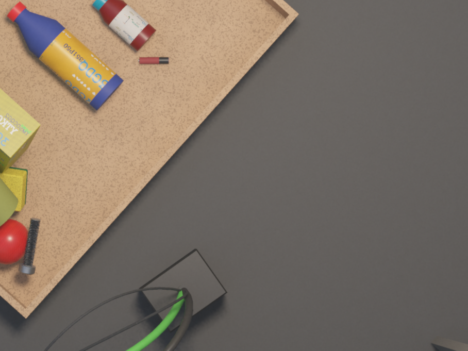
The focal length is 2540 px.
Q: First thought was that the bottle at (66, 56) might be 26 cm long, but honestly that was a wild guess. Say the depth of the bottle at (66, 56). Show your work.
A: Actual span ≈ 19.6 cm
Opposite edges: (12, 8), (110, 95)
Apparent span = sqrt((110 - 12)^2 + (95 - 8)^2) = 131 px
Distance from the camera = focal length * actual span / apparent span = 2540 * 19.6 / 131 = 380.0 cm
